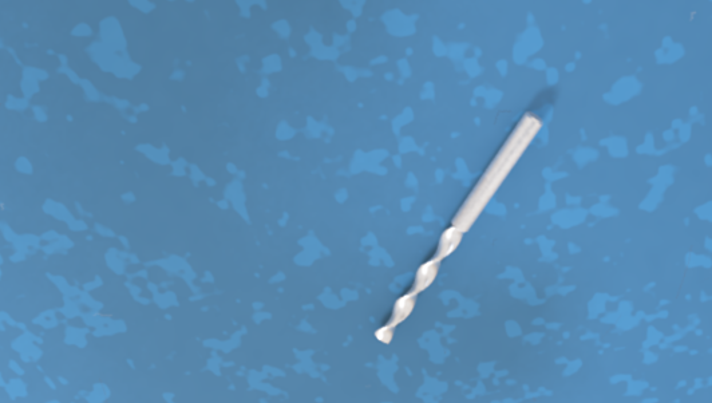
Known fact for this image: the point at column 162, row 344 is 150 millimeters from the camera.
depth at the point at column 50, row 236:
140 millimeters
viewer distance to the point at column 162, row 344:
150 millimeters
